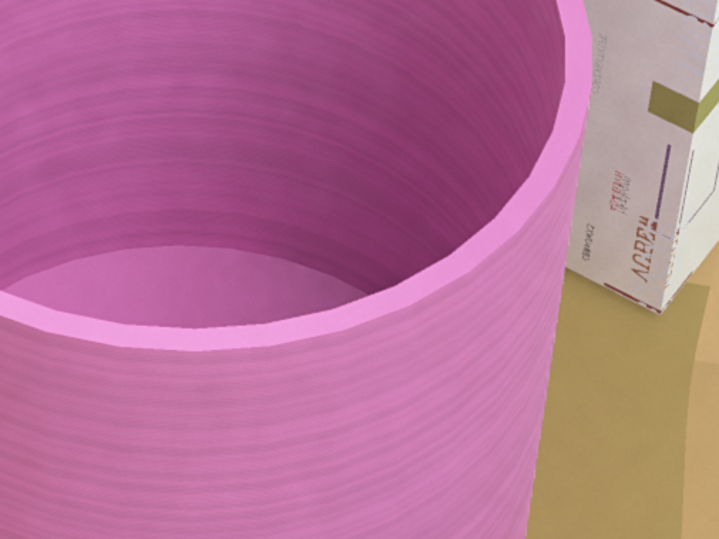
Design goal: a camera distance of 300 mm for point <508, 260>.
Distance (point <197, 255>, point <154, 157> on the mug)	20 mm
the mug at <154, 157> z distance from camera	460 mm
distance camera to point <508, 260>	368 mm
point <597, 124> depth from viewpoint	456 mm
